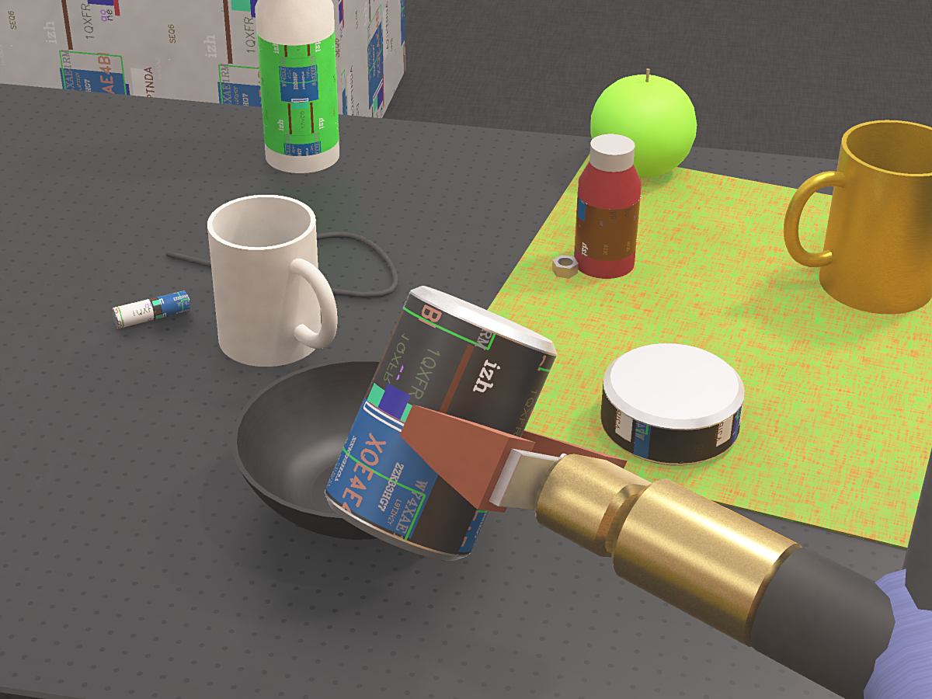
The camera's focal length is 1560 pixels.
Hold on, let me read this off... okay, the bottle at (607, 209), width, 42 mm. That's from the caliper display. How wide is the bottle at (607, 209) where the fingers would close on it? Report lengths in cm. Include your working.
Physical size = 4.2 cm, as given
So the width is 4.2 cm.
